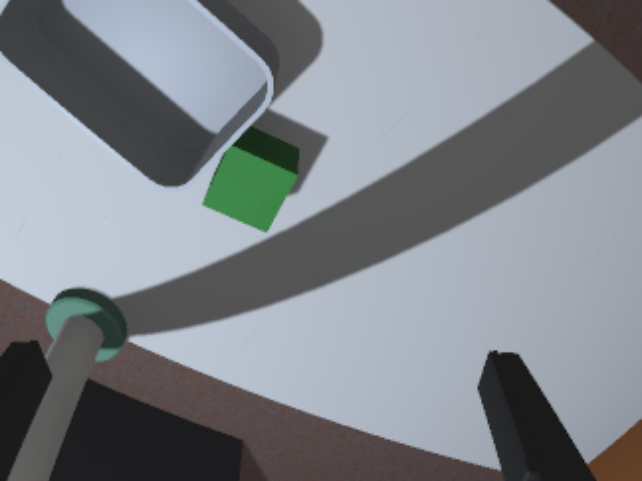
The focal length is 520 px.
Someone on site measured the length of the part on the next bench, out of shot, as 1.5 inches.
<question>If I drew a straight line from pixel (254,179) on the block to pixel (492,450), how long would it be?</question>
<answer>around 20.7 inches</answer>
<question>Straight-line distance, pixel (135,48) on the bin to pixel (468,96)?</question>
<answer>around 10.7 inches</answer>
